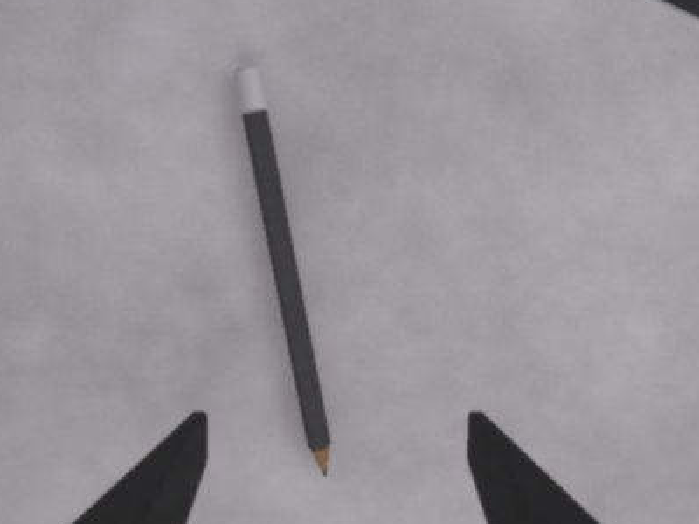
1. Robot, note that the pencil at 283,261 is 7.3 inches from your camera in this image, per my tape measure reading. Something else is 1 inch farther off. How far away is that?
Going by the figure you gave, it's 8.3 inches.
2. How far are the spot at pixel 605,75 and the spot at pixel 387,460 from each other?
It comes to 5.2 inches.
